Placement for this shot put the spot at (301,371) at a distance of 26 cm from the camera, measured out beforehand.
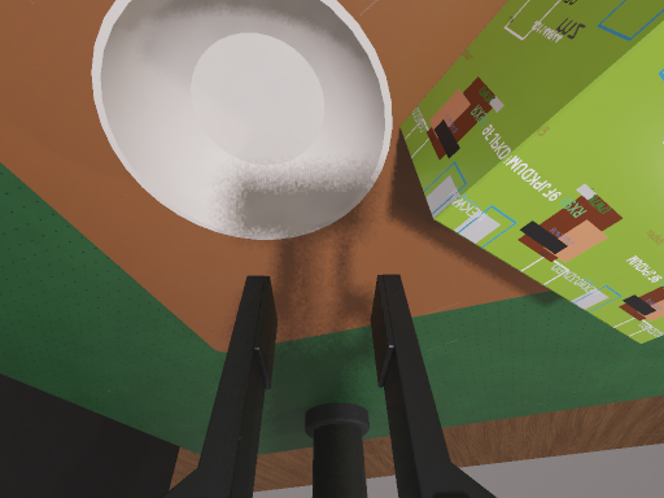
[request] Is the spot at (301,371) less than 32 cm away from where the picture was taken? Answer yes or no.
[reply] Yes
